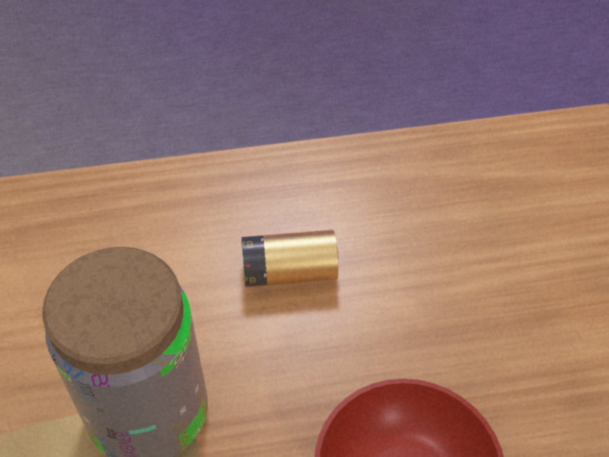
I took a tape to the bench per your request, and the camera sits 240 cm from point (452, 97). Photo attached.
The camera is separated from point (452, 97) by 240 cm.
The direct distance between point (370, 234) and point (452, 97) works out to 173.8 cm.
